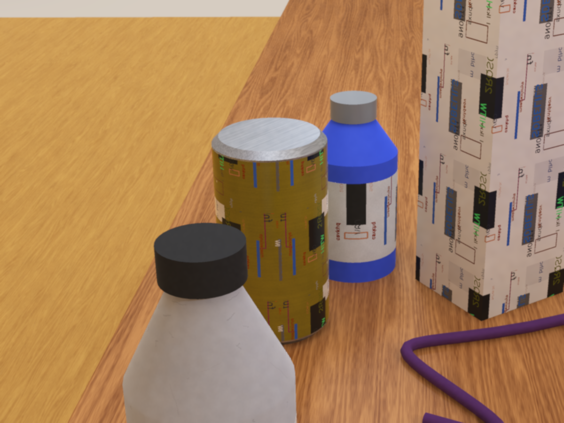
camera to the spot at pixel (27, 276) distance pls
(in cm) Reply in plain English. It's 237.1 cm away.
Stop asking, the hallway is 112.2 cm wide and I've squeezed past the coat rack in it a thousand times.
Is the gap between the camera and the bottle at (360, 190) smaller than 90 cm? Yep.
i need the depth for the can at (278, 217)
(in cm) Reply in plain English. Its depth is about 53.6 cm.
